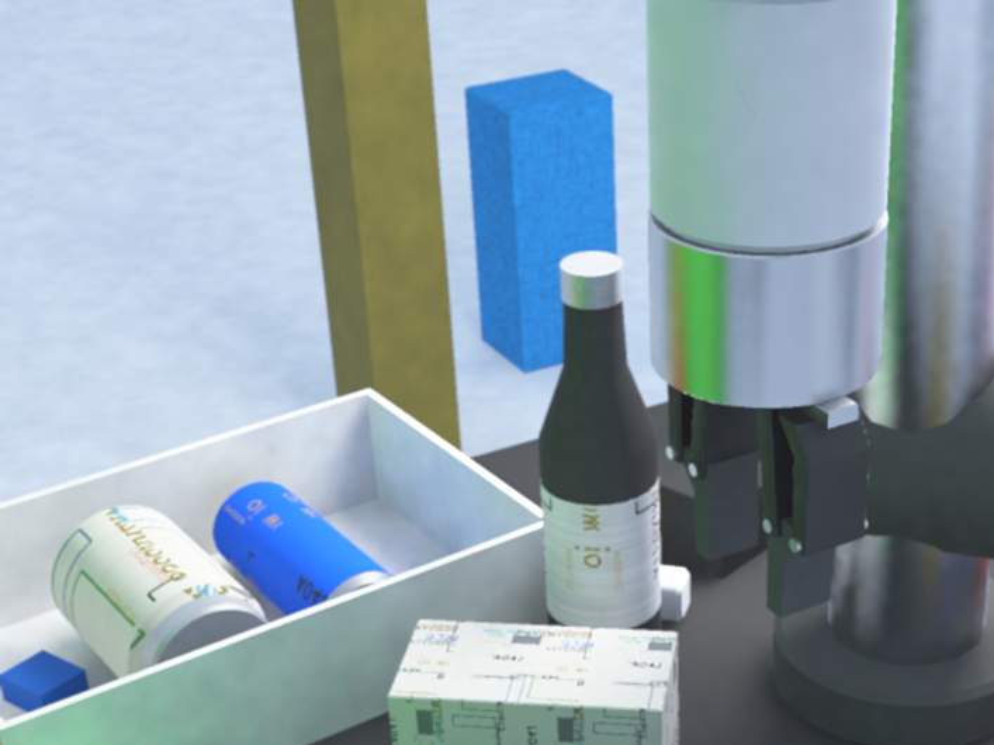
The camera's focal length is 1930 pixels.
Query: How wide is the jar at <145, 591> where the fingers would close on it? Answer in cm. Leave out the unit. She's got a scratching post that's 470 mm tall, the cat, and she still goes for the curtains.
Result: 7.2
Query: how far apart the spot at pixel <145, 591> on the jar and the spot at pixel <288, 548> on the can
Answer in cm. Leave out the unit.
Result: 9.8
